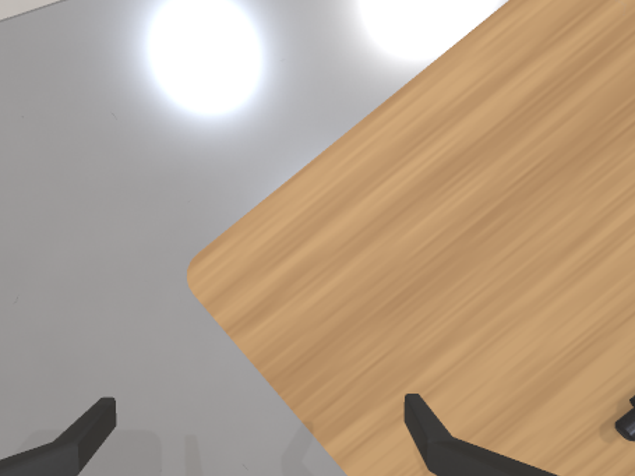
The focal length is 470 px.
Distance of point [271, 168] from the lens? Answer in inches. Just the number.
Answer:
7.9
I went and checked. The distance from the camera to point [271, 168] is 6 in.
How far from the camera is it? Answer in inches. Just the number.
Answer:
6
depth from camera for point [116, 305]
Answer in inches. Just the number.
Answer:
5.9
